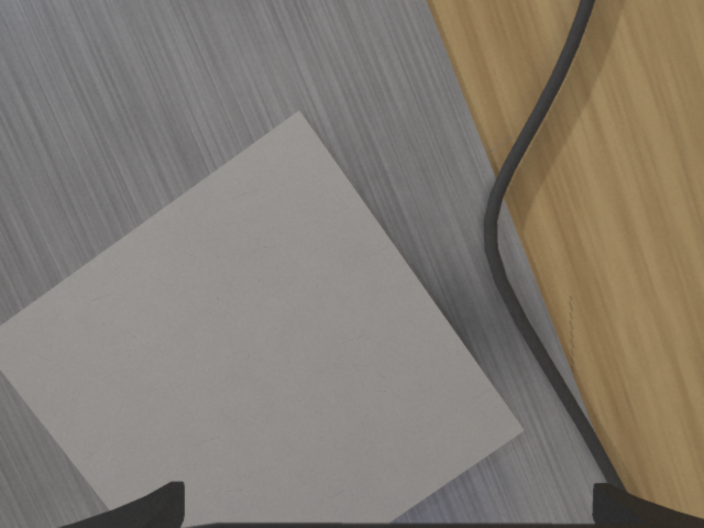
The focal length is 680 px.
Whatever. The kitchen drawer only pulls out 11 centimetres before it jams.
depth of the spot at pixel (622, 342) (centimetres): 19.6
